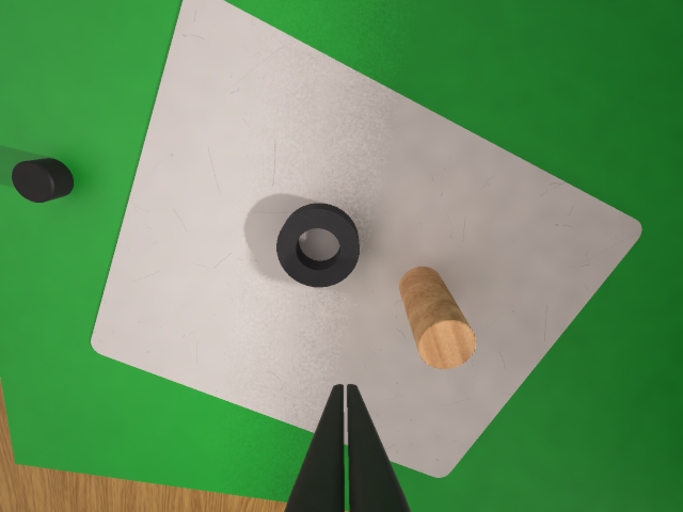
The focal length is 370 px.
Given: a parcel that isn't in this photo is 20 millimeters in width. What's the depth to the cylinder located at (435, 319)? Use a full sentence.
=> In camera coordinates, the cylinder located at (435, 319) has a depth of 215 millimeters.
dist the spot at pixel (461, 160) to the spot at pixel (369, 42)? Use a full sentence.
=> The vector from the spot at pixel (461, 160) to the spot at pixel (369, 42) has a length of 99 millimeters.
